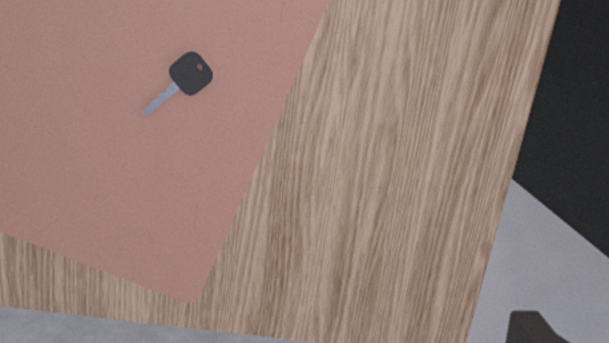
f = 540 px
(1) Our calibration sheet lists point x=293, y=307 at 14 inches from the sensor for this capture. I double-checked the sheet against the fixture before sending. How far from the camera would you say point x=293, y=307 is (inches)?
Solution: 14
